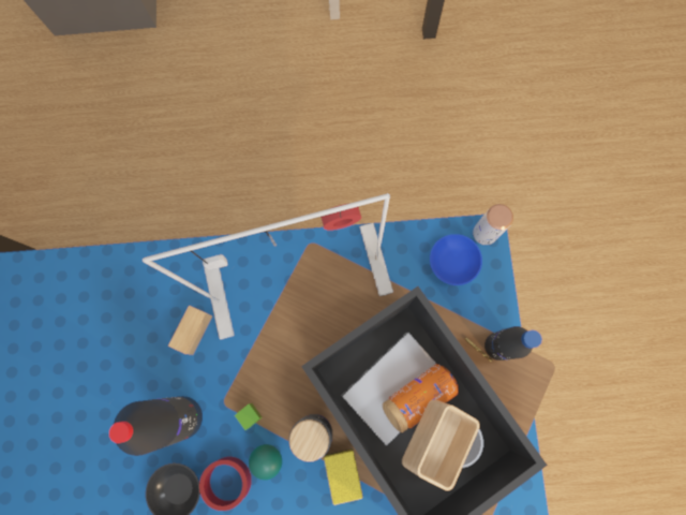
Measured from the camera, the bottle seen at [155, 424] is 90.2 centimetres away.
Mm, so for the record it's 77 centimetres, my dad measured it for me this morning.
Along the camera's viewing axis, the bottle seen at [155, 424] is 77 centimetres out.
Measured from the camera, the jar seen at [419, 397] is 85.9 centimetres away.
